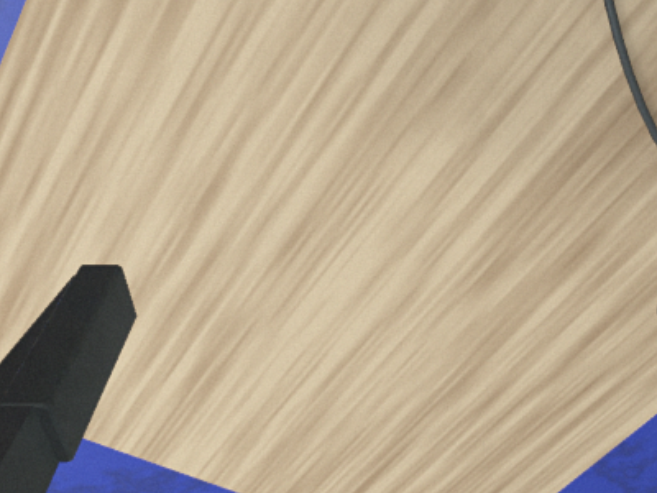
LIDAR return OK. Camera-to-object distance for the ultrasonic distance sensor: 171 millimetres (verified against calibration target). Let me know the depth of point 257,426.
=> Roughly 329 millimetres
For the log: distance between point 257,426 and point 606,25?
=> Roughly 230 millimetres
